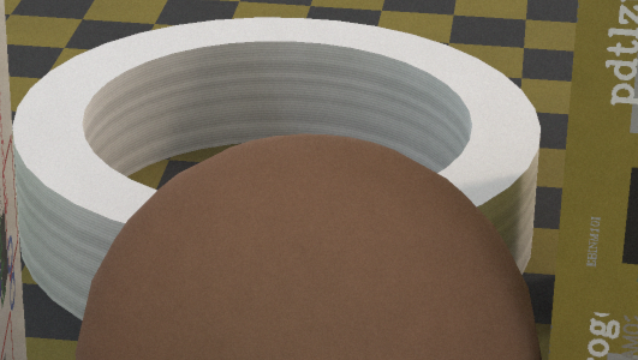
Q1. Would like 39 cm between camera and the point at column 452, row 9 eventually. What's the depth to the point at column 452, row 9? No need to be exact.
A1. Around 48 cm

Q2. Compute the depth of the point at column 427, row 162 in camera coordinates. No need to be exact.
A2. Around 40 cm

